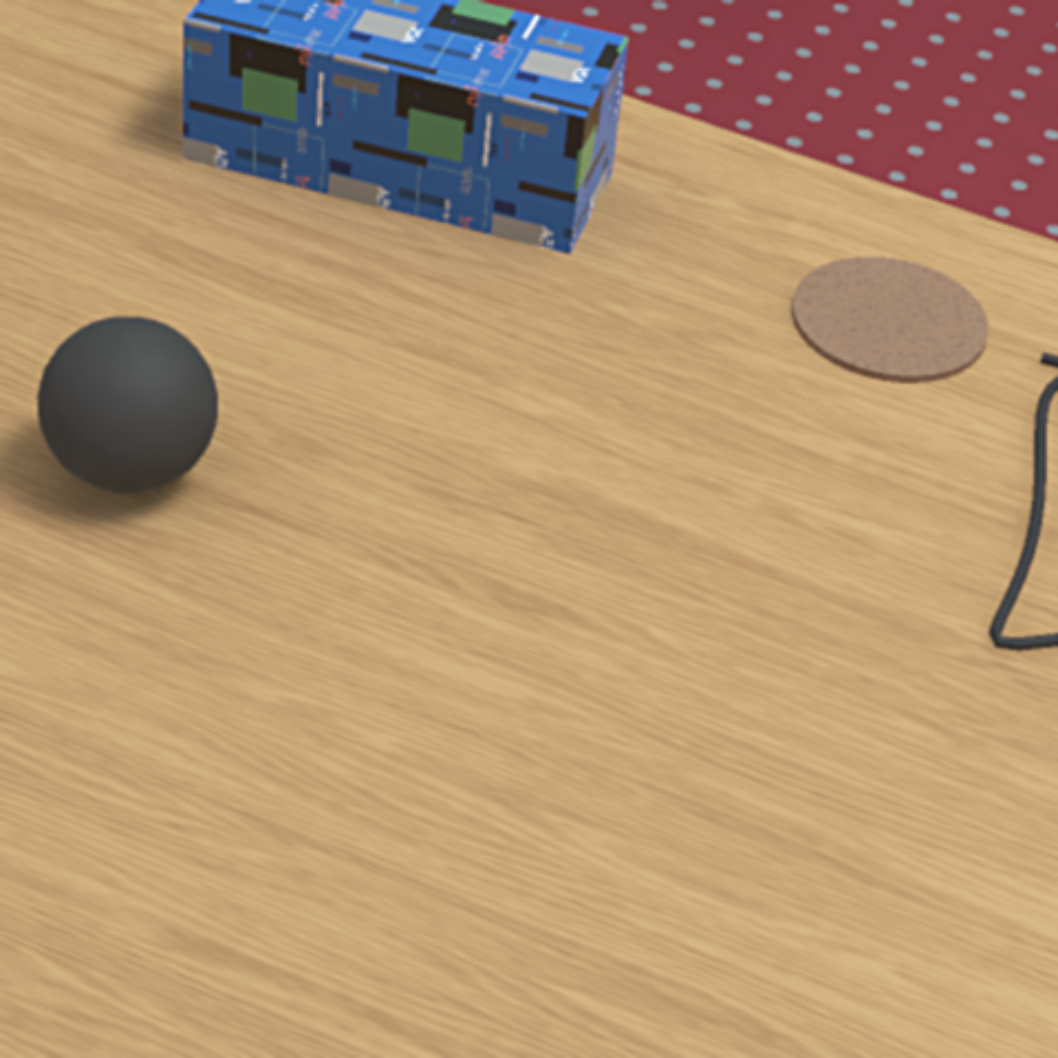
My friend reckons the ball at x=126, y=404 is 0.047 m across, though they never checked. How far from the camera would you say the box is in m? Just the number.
1.16
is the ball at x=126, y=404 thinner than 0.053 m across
No
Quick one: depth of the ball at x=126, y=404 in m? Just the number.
0.989
